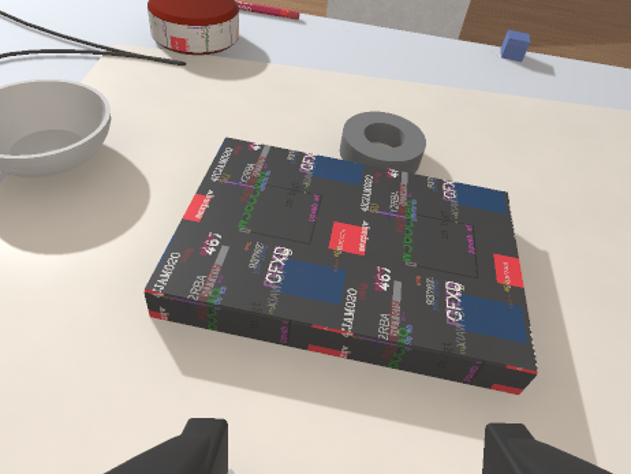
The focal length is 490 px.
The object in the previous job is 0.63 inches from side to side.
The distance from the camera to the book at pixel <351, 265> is 11 inches.
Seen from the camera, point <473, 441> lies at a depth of 9 inches.
